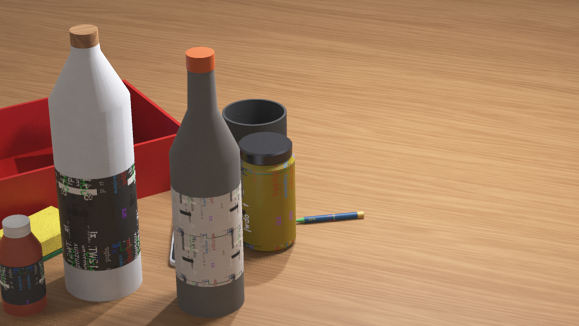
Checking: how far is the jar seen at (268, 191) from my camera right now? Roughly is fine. 1.8m
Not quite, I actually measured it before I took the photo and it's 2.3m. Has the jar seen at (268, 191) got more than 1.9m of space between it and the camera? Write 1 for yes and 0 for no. 1
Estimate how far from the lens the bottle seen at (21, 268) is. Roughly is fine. 2.2m
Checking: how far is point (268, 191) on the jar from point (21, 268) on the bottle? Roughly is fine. 0.4m
